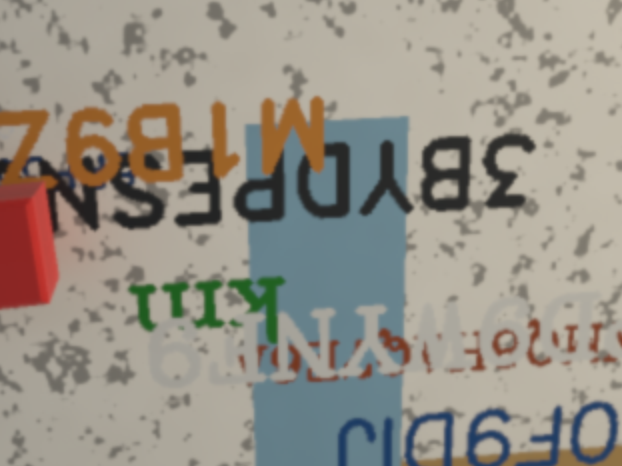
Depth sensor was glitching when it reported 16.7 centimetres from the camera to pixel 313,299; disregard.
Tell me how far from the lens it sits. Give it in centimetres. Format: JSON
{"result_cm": 21.2}
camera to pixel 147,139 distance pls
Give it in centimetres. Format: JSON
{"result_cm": 19.5}
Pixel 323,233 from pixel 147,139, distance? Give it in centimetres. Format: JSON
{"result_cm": 5}
